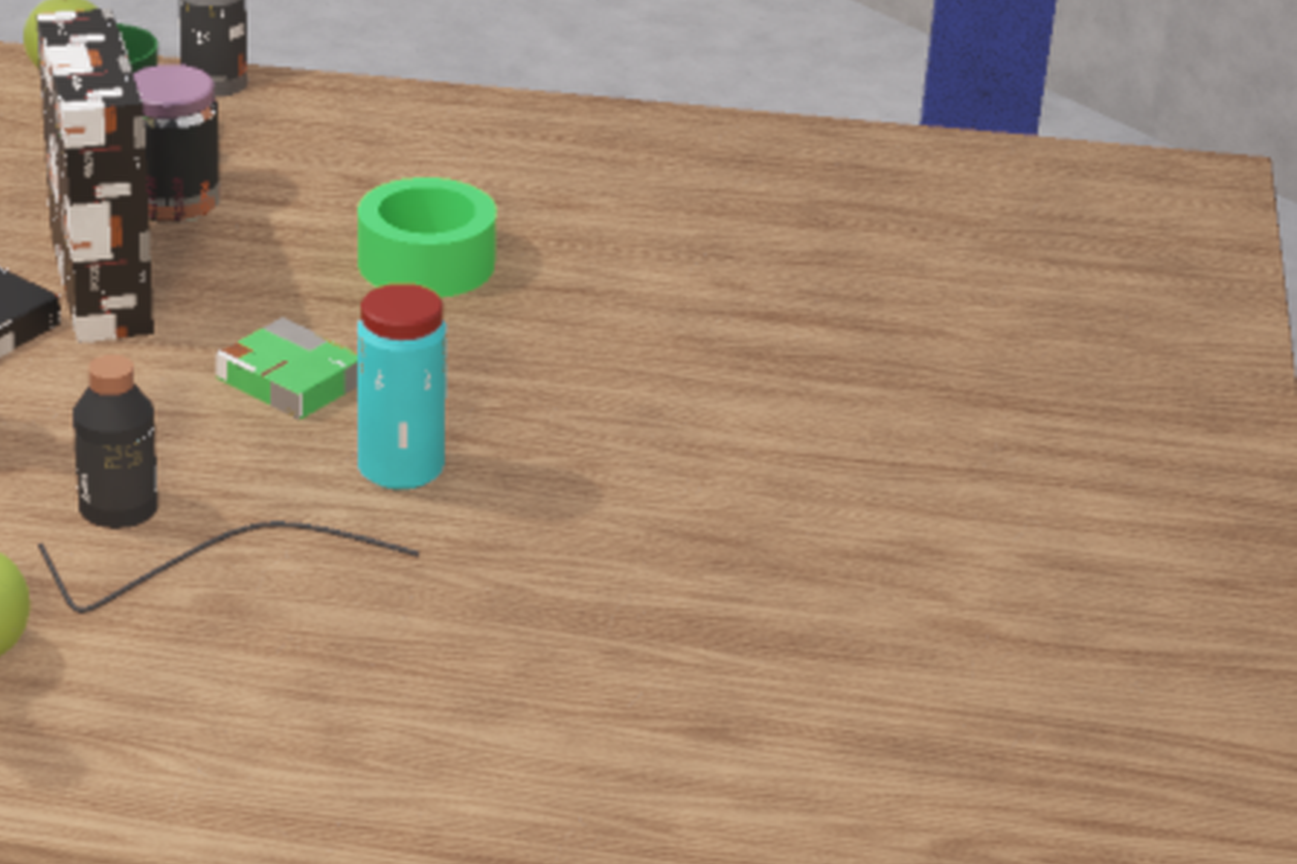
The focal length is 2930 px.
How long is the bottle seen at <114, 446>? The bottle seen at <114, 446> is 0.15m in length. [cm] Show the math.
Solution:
True size = 15.0 cm (from the question)
There's nothing to calculate: the length is 15.0 cm.
